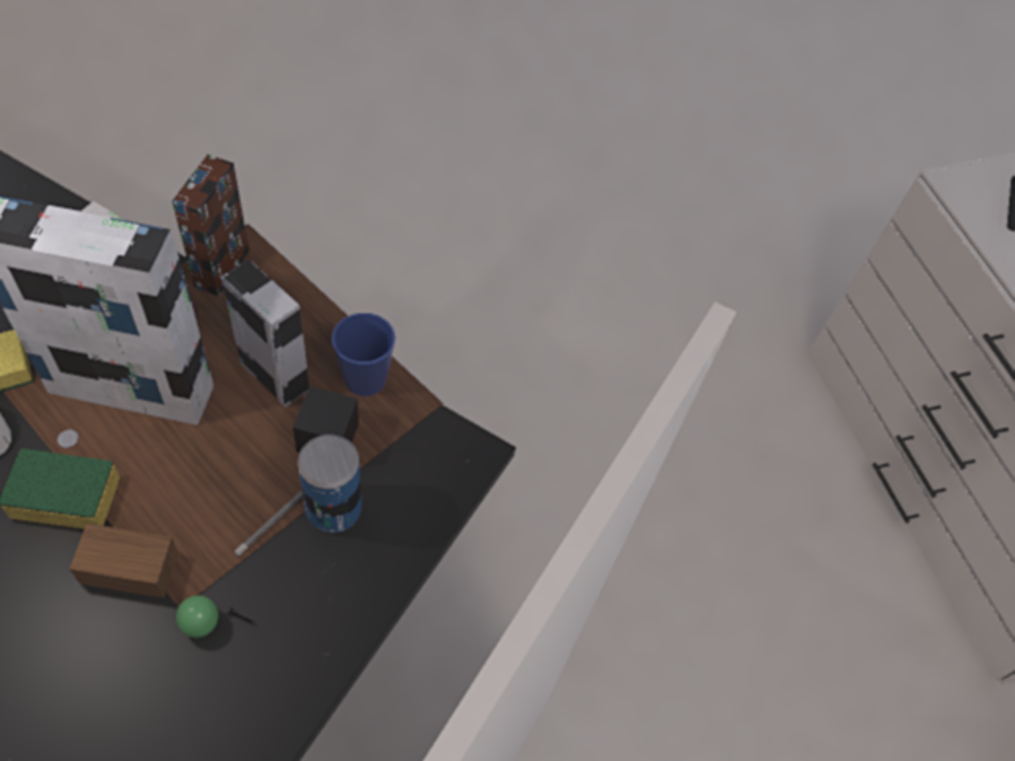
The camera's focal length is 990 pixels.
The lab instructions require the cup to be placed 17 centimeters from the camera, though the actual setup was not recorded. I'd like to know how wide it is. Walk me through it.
Distance from the camera ≈ 125.1 cm
Edges: (335, 354), (391, 354)
Apparent span = 391 − 335 = 56 px
Real span = distance from the camera × apparent span ÷ focal length = 125.1 × 56 ÷ 990 = 7.1 cm
